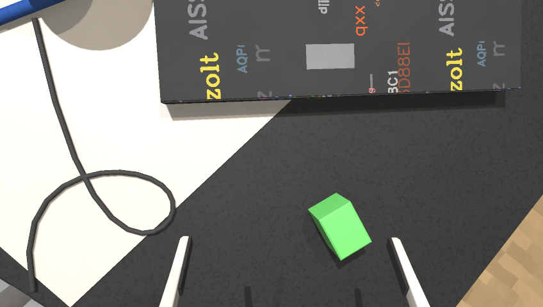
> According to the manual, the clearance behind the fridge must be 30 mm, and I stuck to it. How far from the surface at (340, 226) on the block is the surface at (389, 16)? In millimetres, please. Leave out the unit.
135
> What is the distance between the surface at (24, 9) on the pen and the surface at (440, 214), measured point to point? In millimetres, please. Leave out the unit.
302
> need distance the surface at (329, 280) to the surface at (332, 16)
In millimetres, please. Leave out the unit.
178
